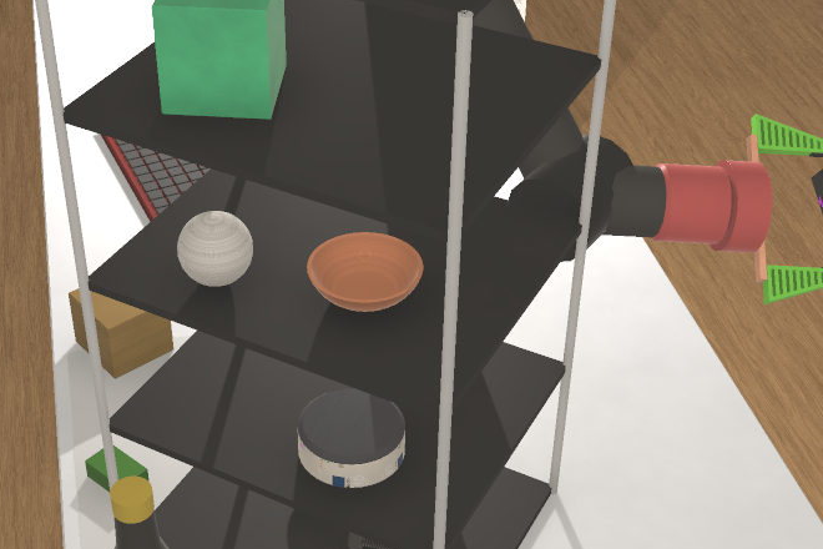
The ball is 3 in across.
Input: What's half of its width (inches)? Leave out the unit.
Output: 1.5
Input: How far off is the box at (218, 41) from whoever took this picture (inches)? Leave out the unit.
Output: 51.4
